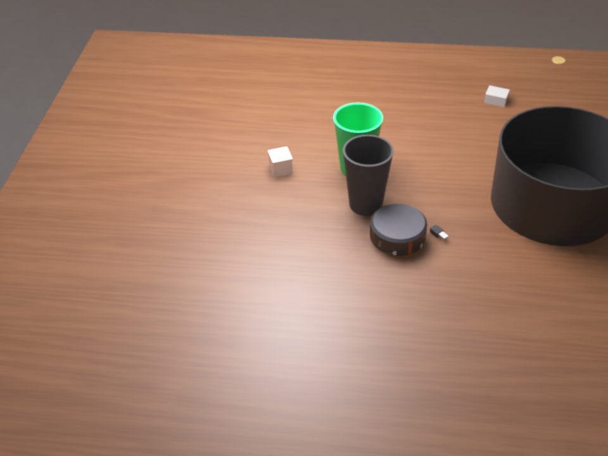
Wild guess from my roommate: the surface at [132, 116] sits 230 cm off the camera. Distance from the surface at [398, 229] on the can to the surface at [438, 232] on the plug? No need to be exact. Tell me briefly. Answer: Roughly 7 cm in a straight line.
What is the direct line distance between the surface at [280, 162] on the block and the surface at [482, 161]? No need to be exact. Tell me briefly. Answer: The distance is about 34 cm.
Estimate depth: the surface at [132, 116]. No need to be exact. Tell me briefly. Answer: About 146 cm from the camera.
